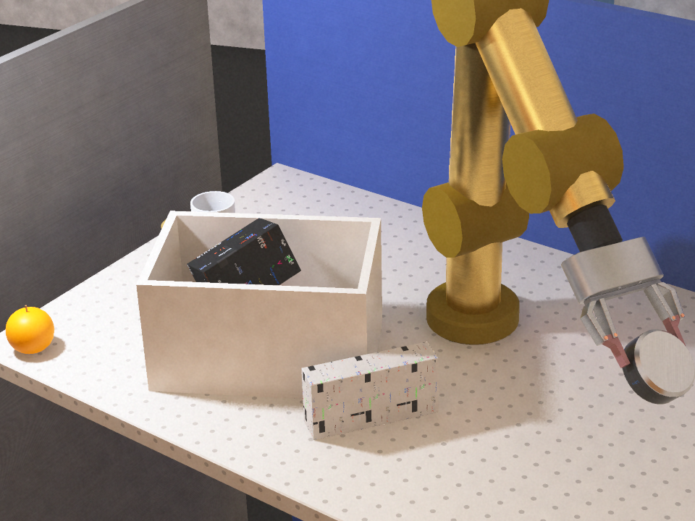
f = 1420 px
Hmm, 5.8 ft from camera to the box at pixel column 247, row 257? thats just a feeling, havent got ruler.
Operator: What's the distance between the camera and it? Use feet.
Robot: That's 6.2 ft.
